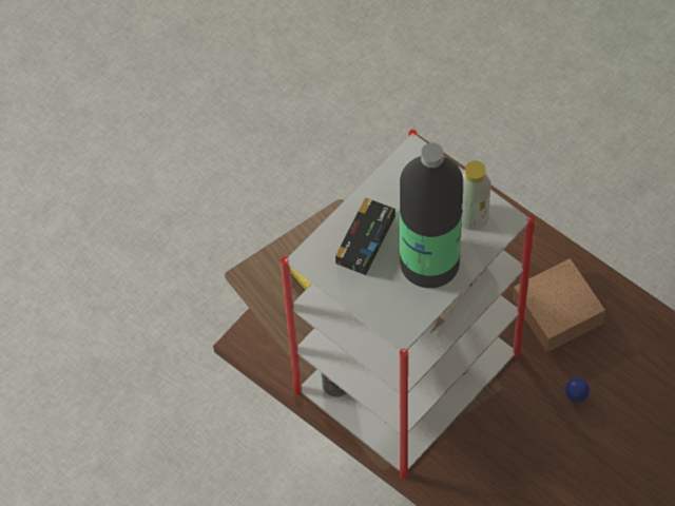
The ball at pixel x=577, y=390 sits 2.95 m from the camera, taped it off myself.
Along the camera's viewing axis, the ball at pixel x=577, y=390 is 2.95 m out.
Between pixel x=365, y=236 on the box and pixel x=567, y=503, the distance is 0.52 m.
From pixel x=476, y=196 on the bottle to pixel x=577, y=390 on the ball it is 0.46 m.
